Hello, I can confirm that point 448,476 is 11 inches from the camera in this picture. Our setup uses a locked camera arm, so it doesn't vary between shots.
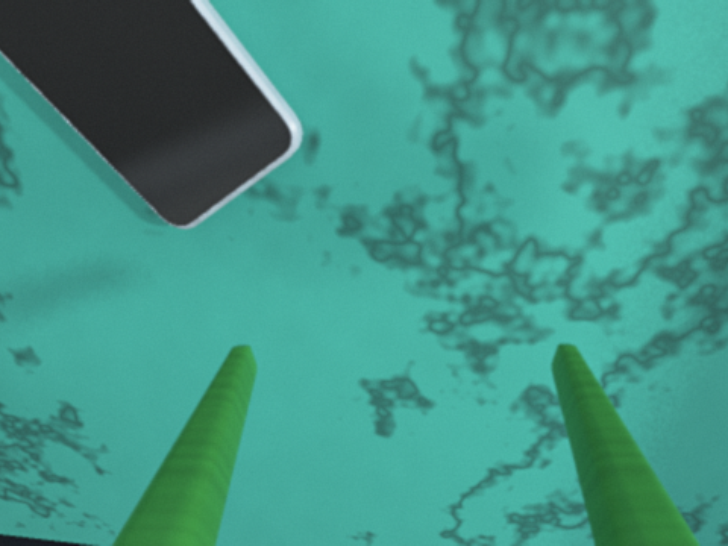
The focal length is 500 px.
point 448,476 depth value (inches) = 11
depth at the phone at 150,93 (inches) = 7.2
